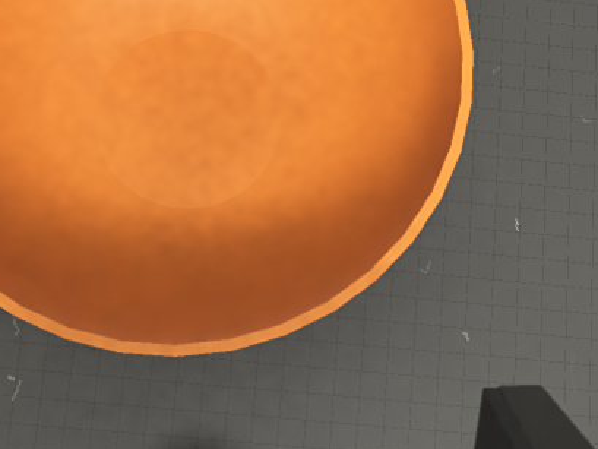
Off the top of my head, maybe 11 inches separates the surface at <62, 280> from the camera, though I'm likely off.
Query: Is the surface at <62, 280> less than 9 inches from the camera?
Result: Yes
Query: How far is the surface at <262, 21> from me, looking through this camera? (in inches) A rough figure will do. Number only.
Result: 10
